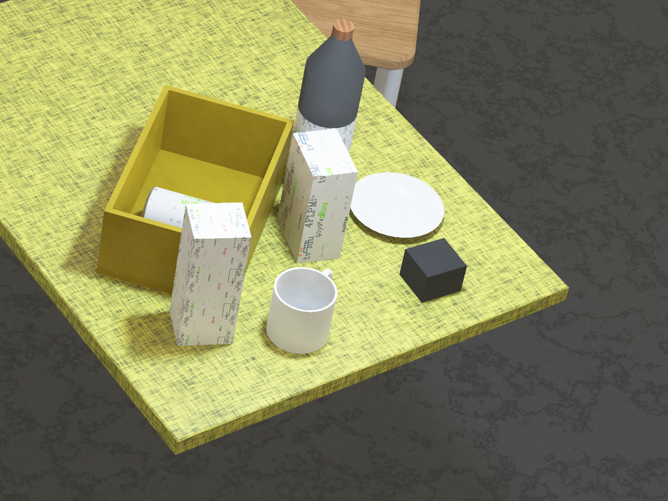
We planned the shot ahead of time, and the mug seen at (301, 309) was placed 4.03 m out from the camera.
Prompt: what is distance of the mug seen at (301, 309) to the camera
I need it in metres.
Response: 4.03 m

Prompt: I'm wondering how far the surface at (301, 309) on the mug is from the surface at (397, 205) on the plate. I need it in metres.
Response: 0.4 m

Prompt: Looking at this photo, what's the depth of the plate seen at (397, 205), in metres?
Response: 4.36 m

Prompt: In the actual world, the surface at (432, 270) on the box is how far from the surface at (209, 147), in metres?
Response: 0.44 m

